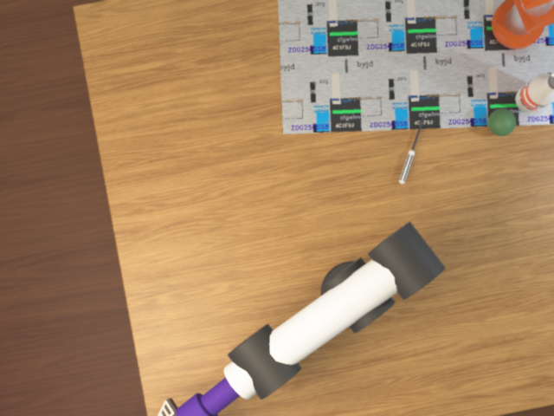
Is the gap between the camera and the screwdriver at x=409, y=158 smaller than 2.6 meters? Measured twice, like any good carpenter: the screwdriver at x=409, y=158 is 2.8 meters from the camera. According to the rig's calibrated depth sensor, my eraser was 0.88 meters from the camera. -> no
